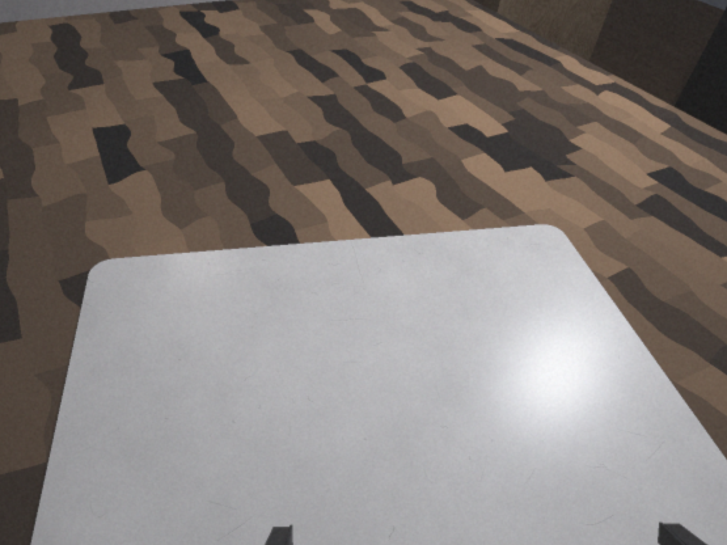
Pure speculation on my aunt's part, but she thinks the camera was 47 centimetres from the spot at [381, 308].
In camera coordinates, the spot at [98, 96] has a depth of 61 centimetres.
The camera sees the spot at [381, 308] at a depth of 40 centimetres.
